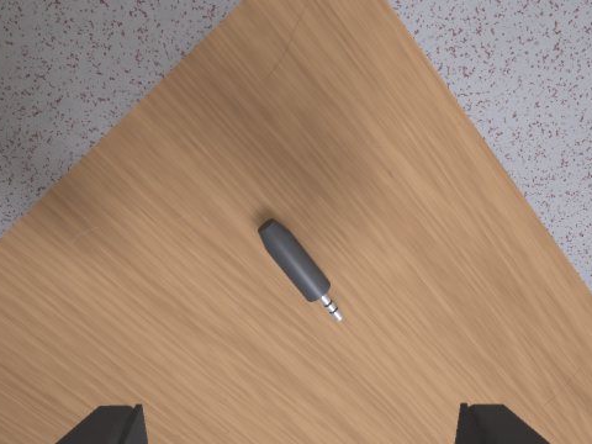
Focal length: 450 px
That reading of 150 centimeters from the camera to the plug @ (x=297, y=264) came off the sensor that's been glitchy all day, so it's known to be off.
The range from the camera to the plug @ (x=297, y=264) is 15 centimeters.
